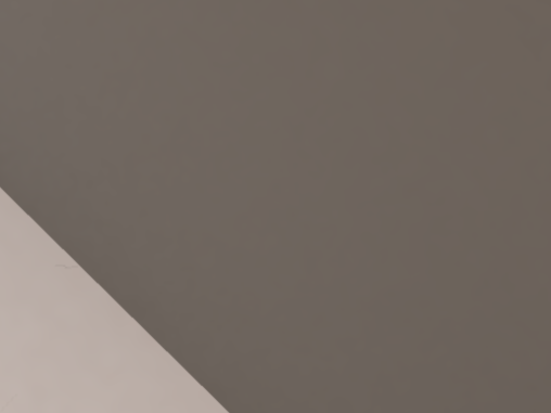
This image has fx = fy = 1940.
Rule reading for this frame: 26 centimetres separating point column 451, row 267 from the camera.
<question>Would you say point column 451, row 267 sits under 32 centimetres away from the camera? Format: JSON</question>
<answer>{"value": true}</answer>
